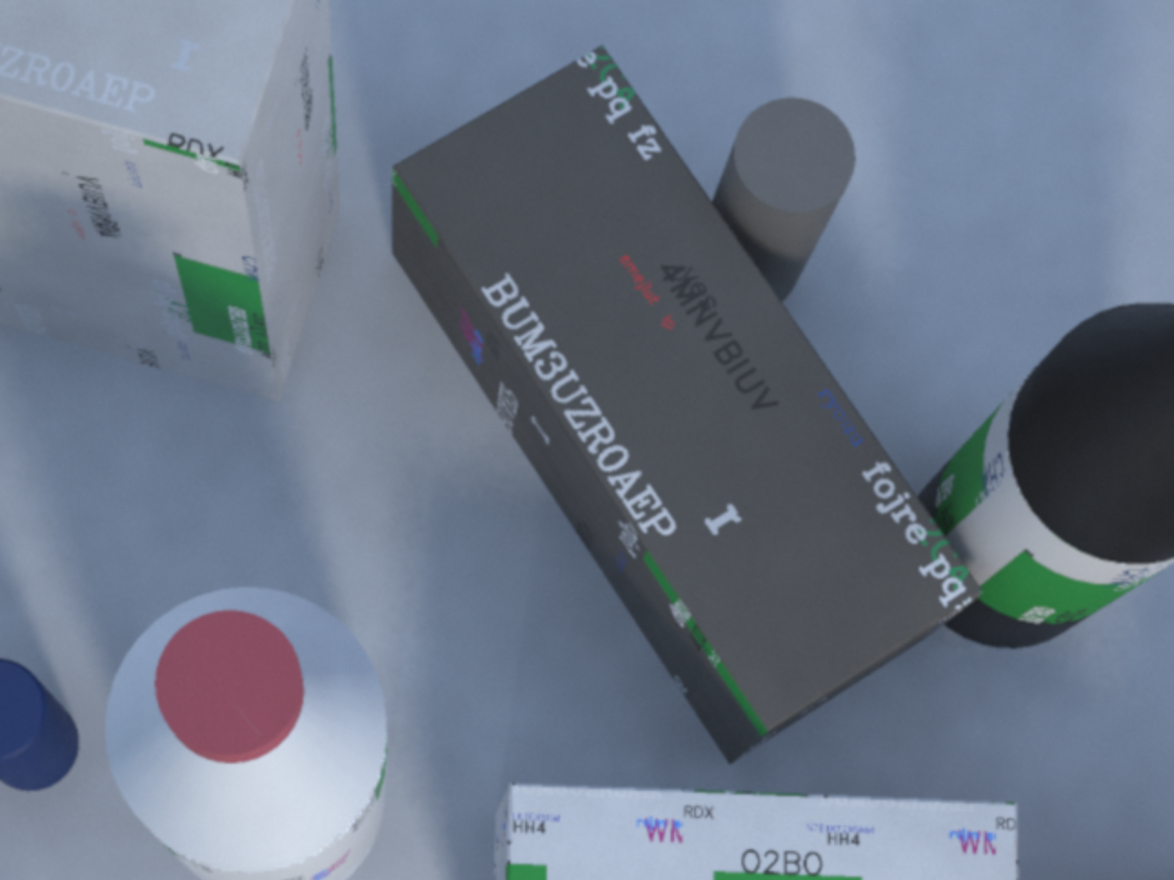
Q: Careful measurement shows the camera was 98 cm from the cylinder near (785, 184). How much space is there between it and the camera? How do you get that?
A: Depth ≈ 98.0 cm (as stated)
Answer: 98.0 cm
